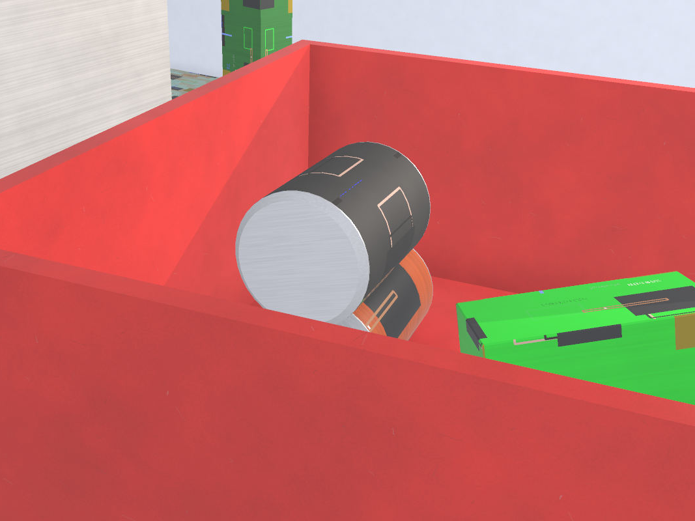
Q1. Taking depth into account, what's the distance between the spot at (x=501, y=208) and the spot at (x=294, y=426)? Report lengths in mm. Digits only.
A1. 394

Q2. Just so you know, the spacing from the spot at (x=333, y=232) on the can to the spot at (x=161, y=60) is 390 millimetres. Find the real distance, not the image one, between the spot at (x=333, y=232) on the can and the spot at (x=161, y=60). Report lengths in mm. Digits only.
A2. 390

